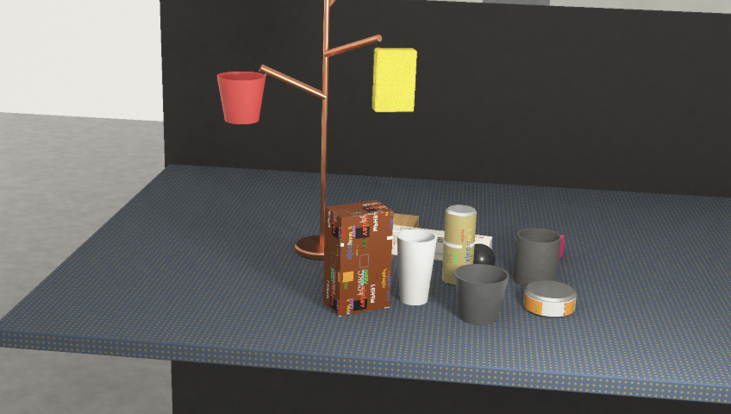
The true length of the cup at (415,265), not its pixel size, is 0.13 m.
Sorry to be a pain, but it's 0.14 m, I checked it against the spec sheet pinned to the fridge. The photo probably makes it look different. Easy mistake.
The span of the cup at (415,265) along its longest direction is 0.14 m.
